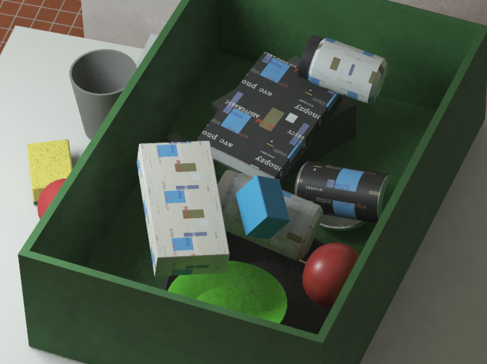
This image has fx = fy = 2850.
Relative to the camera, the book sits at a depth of 3.73 metres.
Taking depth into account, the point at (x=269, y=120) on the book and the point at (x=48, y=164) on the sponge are 0.3 metres apart.
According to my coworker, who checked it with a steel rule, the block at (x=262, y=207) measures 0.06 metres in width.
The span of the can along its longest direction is 0.13 metres.
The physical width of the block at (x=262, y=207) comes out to 0.06 metres.
